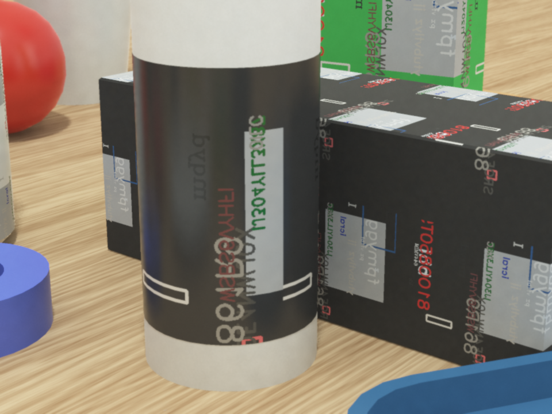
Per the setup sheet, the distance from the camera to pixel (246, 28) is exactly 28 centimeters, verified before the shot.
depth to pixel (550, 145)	30.7 centimeters
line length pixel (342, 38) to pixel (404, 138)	17 centimeters
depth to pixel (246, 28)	28 centimeters
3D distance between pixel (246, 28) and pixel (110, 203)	15.5 centimeters
